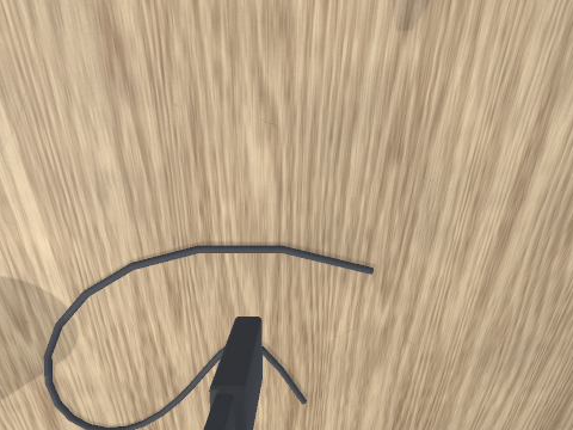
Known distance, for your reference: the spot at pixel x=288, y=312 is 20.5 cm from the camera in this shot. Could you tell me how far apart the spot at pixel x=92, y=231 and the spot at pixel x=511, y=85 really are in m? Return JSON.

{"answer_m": 0.161}

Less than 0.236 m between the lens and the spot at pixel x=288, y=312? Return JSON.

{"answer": true}

